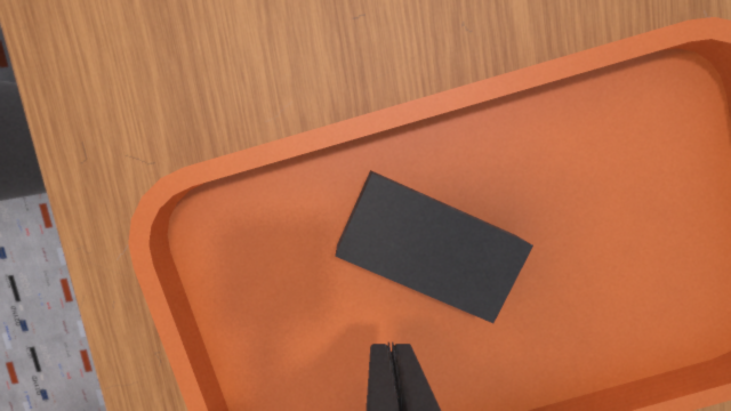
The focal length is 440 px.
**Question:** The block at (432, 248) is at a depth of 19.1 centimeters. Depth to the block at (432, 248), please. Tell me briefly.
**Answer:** The stated value is 19.1 centimeters.

